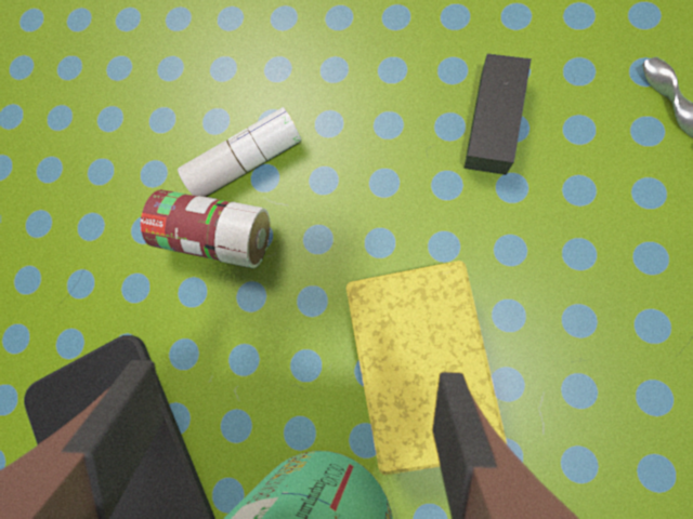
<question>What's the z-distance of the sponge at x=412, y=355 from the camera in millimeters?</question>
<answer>213</answer>
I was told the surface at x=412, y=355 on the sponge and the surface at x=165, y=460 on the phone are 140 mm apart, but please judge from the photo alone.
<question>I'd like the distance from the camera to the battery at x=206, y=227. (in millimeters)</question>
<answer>241</answer>
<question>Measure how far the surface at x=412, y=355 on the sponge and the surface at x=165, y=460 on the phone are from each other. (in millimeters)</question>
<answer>145</answer>
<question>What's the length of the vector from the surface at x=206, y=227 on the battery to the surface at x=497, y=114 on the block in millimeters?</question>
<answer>164</answer>
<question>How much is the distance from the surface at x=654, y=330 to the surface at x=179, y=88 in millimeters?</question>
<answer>305</answer>
